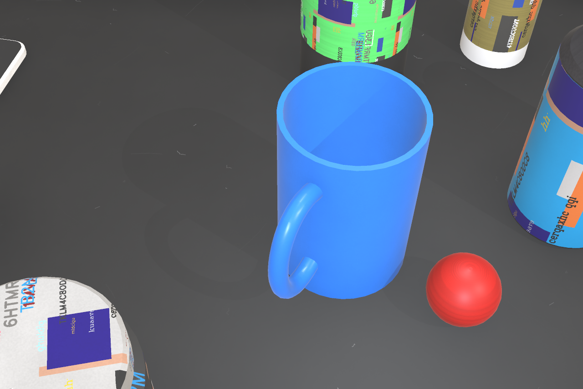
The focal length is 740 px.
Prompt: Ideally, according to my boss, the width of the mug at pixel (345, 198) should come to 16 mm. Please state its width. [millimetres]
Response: 71 mm.

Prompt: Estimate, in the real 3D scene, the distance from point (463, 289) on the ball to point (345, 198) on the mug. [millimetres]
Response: 84 mm.

